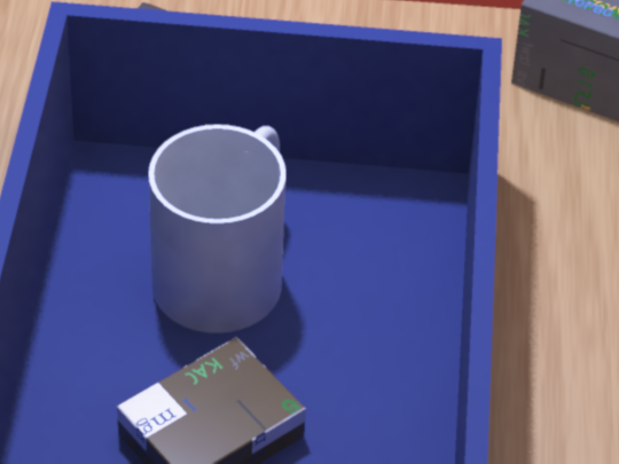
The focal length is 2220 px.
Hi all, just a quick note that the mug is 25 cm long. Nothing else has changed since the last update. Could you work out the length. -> From what you told me, 25 cm.
